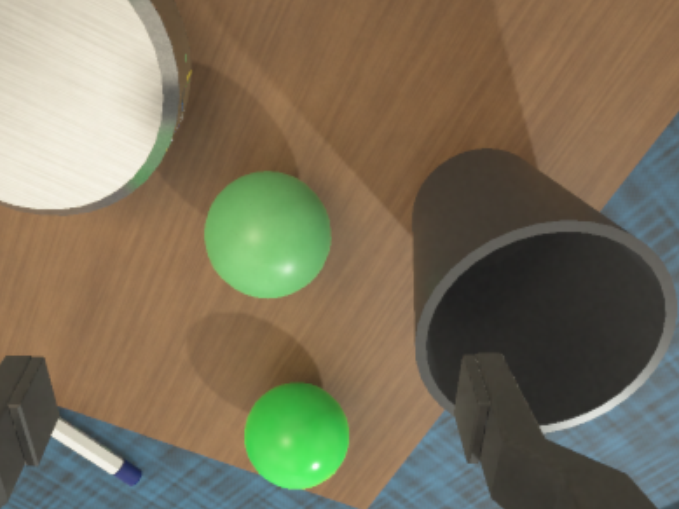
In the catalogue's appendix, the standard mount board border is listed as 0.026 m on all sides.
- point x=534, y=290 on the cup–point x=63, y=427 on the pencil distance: 0.202 m
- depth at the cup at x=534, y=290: 0.246 m
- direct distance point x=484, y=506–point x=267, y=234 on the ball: 0.202 m
